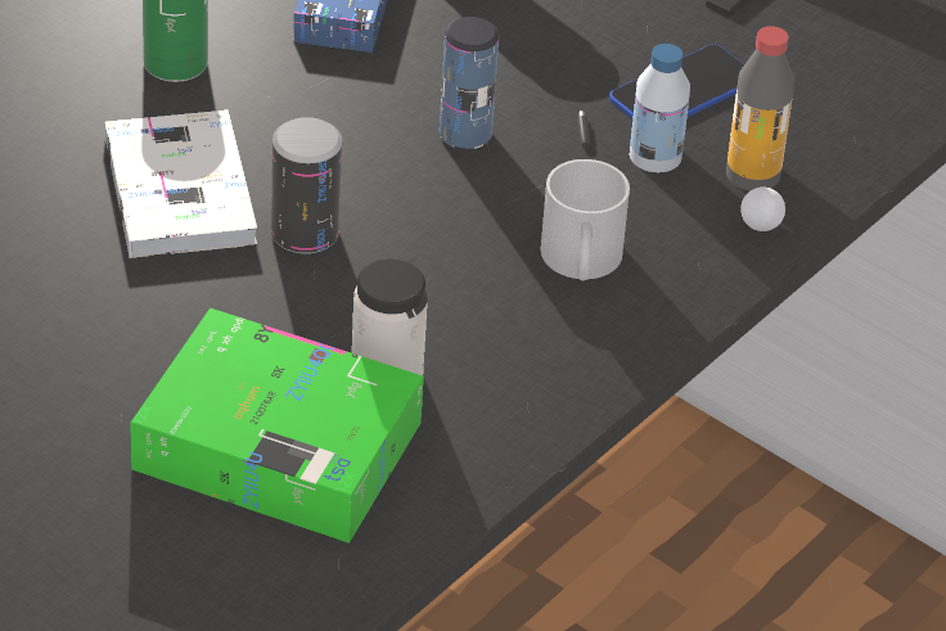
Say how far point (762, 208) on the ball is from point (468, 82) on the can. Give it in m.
Straight line: 0.31 metres.

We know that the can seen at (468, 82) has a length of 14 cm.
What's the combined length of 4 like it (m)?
It works out to 0.56 metres.

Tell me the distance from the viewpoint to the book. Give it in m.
3.24 metres from the camera.

